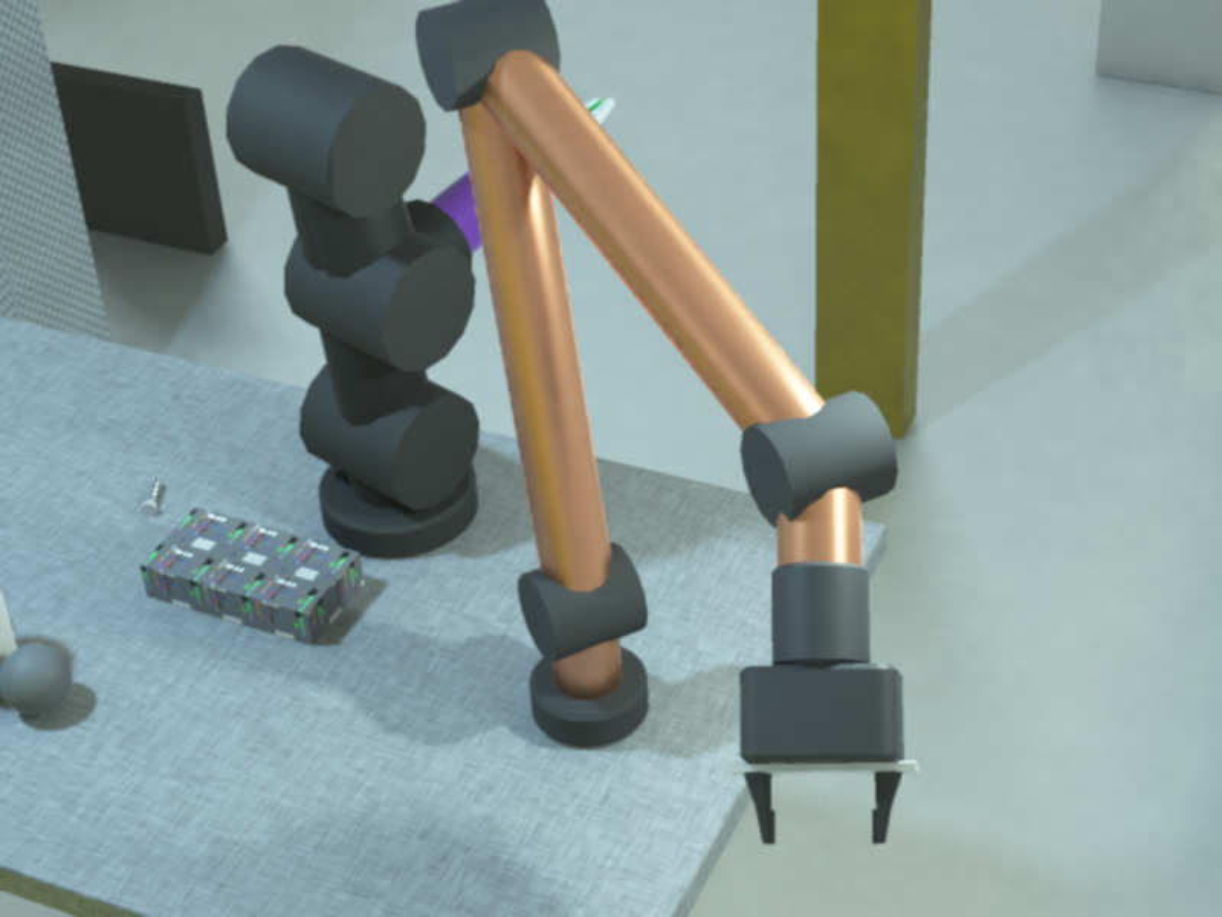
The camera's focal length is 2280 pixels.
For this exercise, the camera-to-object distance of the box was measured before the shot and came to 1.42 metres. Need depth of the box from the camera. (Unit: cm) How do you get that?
Distance from the camera ≈ 142.0 cm (as stated)
There's nothing to calculate: the depth is 142.0 cm.
